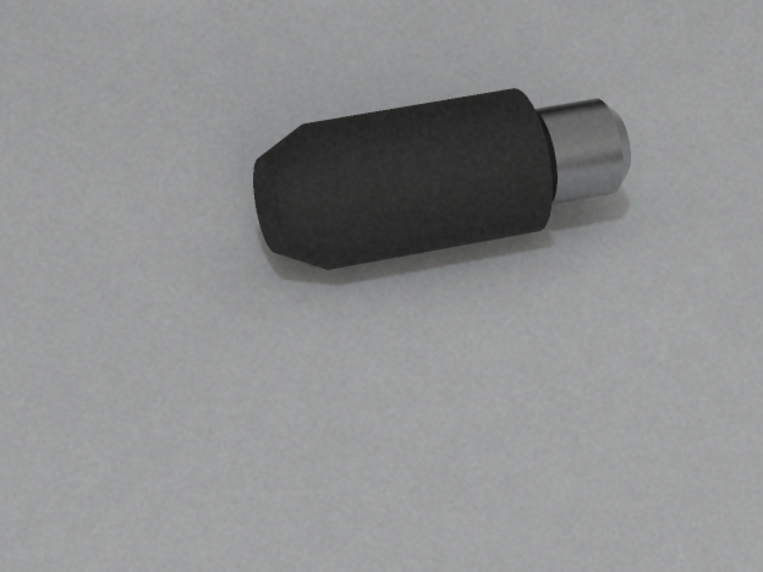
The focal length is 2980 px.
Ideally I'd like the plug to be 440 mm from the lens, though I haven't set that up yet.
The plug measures 20 mm across.
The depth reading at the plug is 404 mm.
